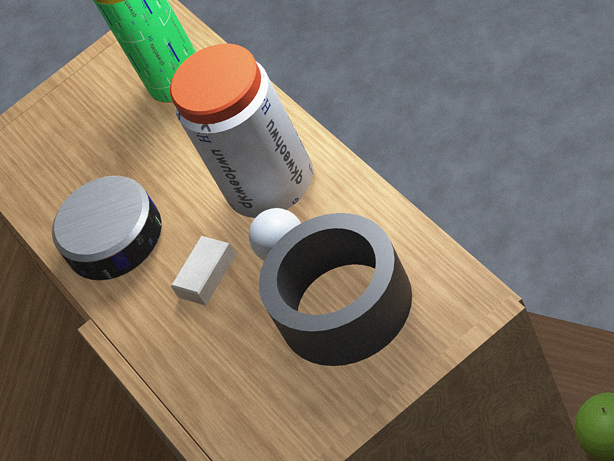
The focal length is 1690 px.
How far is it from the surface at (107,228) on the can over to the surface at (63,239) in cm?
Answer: Roughly 4 centimeters in a straight line.
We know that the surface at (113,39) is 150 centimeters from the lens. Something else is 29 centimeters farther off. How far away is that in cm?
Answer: It works out to 179 centimeters.
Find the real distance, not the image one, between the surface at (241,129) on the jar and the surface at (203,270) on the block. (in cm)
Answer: I get 12 centimeters.
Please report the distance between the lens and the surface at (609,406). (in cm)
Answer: It's 176 centimeters away.
